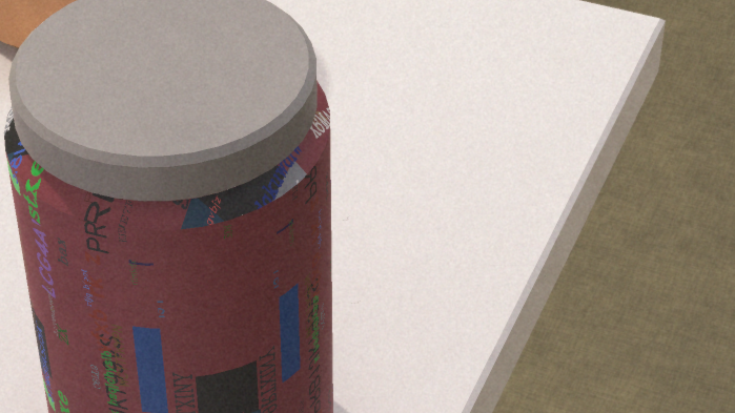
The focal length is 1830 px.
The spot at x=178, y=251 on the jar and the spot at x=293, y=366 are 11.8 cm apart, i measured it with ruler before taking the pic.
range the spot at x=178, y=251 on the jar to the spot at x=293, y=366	11.8 cm.
